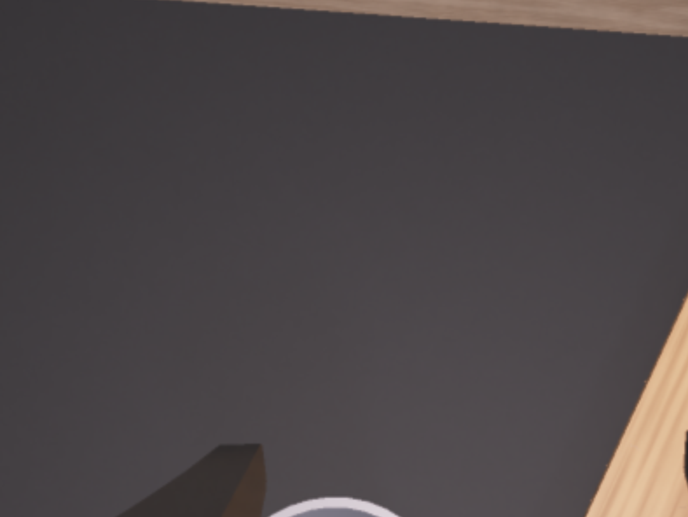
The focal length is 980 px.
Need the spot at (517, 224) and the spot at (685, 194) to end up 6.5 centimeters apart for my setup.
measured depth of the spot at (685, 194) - 46.8 centimeters
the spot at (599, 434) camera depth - 40.7 centimeters
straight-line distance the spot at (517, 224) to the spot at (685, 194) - 8.6 centimeters
